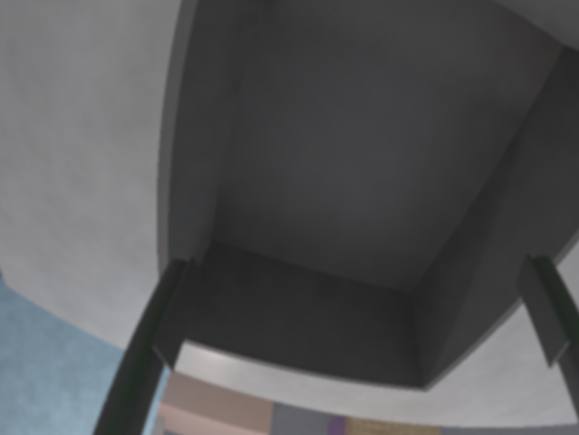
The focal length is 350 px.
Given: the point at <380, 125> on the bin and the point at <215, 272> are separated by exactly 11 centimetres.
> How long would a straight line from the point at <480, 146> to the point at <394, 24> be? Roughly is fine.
7 centimetres
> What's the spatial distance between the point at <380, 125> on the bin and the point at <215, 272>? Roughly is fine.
11 centimetres
